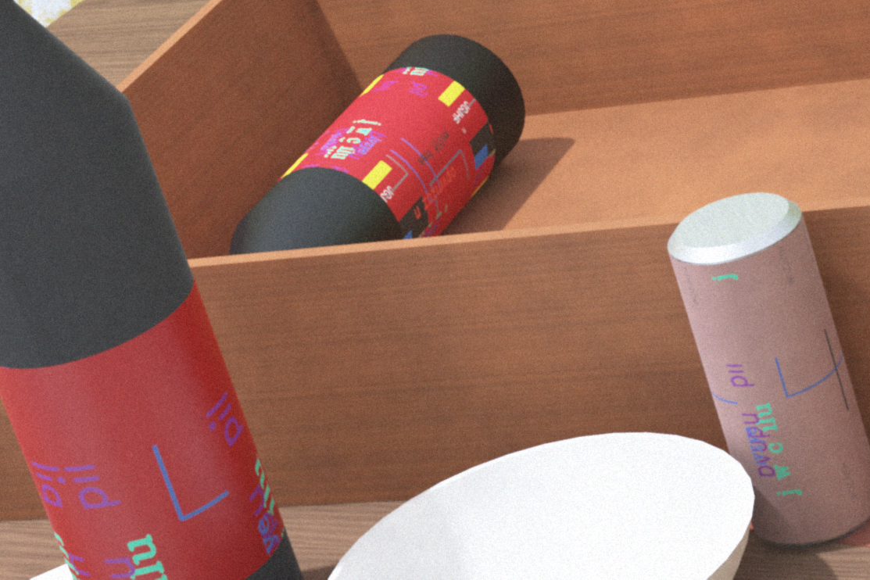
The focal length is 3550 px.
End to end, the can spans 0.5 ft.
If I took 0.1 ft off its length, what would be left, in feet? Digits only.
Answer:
0.4
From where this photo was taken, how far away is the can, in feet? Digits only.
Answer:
4.8
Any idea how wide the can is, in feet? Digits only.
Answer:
0.2
